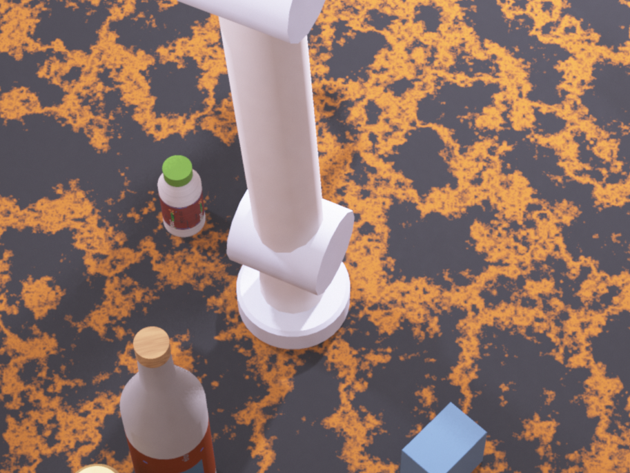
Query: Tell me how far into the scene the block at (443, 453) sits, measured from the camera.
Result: 5.6 feet
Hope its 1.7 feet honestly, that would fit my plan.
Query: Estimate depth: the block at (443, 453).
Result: 5.6 feet
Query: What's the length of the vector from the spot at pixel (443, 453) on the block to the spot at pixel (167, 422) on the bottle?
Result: 0.9 feet
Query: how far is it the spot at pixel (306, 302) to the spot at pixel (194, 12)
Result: 1.4 feet
